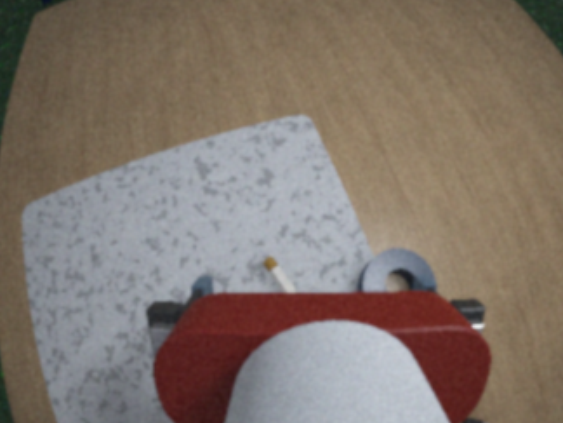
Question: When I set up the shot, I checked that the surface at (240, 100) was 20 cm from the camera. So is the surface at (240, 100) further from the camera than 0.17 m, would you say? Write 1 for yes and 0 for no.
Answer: 1

